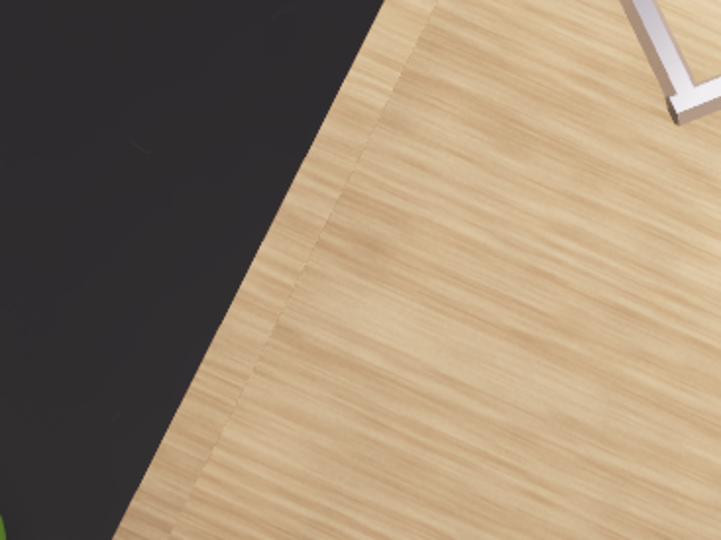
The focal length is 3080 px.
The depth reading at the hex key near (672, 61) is 72 centimeters.
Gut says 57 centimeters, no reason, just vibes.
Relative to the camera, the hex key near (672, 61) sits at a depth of 72 centimeters.
